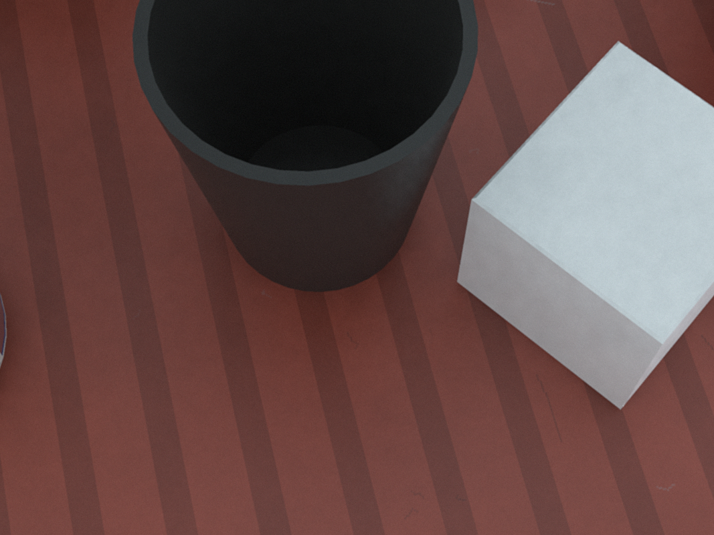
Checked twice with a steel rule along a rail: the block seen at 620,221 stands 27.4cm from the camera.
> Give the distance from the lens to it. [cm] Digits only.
27.4
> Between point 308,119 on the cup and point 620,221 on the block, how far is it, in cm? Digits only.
9.5
